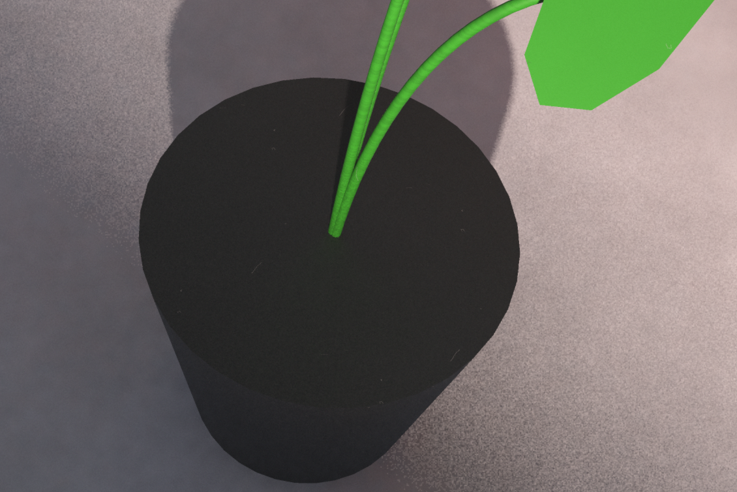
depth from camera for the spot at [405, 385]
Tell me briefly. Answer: 52.6 centimeters.
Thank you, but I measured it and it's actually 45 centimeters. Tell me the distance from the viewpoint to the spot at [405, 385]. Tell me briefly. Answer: It's 45 centimeters away.
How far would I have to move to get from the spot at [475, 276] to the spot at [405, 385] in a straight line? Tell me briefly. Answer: I get 4.6 centimeters.
